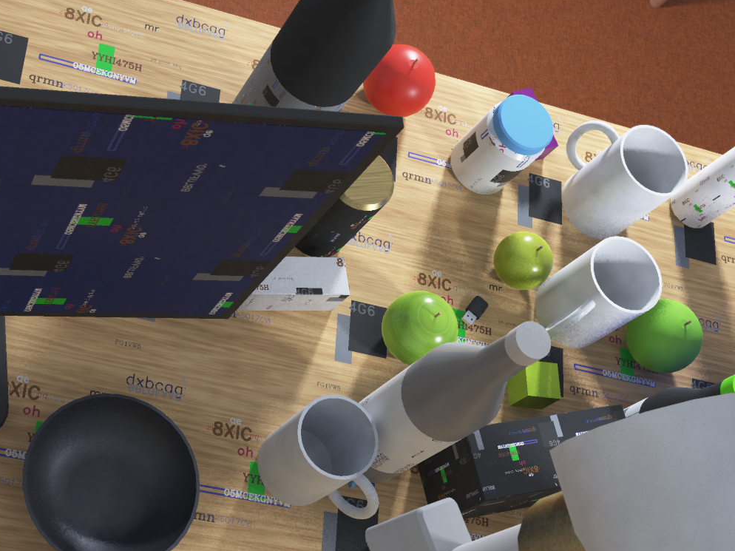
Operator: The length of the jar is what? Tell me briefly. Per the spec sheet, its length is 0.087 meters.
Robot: Along its longest axis, the jar measures 0.087 meters.
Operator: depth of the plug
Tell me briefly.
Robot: Along the camera's viewing axis, the plug is 0.999 meters out.
